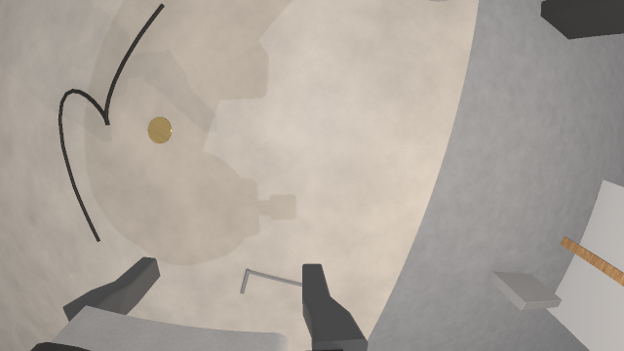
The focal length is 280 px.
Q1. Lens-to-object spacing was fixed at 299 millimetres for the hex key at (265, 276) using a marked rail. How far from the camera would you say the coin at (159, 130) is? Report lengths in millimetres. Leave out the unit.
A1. 254

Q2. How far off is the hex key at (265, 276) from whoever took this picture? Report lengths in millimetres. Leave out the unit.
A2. 299

